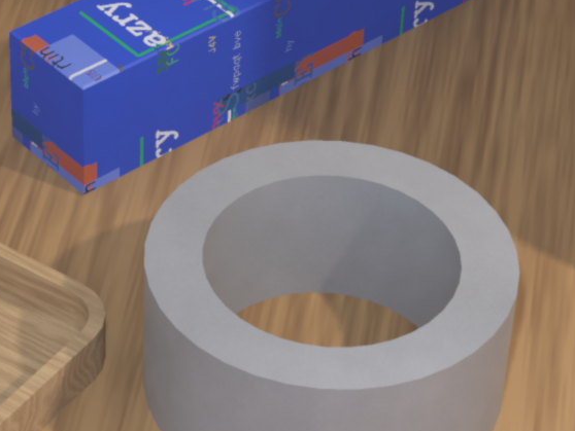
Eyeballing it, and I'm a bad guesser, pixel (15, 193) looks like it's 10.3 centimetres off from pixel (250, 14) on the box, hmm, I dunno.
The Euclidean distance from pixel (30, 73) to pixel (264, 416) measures 17.1 centimetres.
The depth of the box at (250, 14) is 85.5 centimetres.
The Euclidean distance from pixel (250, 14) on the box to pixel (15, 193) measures 9.8 centimetres.
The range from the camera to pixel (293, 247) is 80.1 centimetres.
